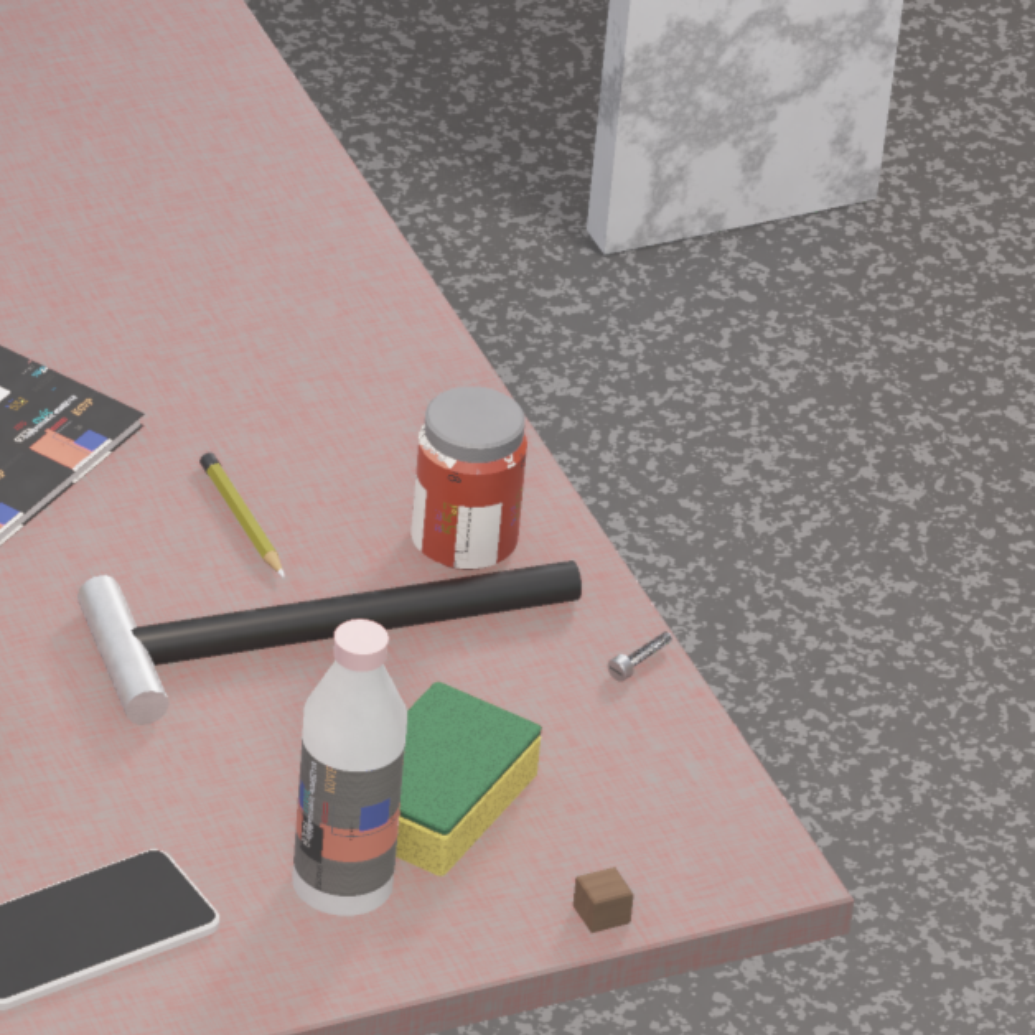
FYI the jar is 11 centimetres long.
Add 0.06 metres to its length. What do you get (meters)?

0.17

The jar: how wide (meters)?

0.06

